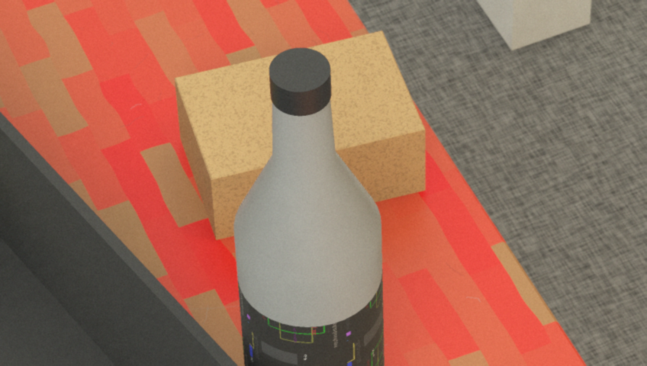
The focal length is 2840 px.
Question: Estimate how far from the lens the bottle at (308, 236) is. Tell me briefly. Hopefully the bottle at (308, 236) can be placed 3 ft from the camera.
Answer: The z-distance from the camera to the bottle at (308, 236) is 5 ft.

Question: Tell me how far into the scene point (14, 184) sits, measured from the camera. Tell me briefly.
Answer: The camera is separated from point (14, 184) by 5 ft.

